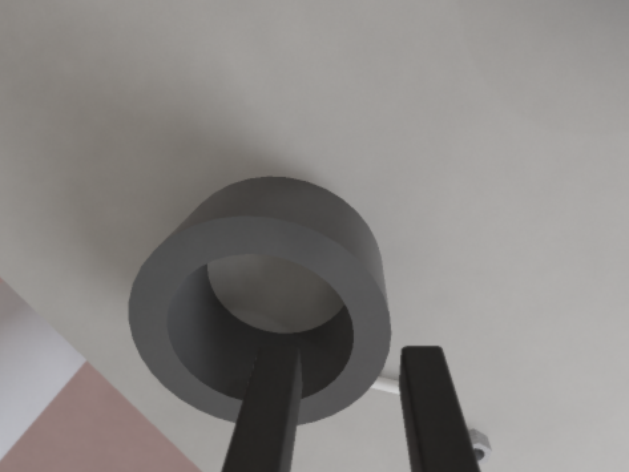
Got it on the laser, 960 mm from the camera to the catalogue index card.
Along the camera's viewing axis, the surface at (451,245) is 190 mm out.
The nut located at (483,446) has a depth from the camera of 234 mm.
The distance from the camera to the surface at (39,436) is 1330 mm.
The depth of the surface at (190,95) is 170 mm.
